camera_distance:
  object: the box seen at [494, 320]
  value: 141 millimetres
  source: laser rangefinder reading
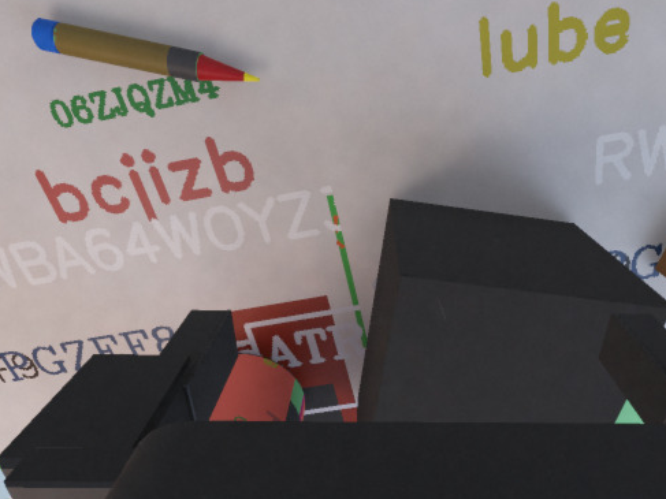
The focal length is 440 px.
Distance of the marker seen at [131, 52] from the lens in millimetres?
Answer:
186 millimetres
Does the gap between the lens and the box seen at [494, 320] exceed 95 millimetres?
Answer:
yes
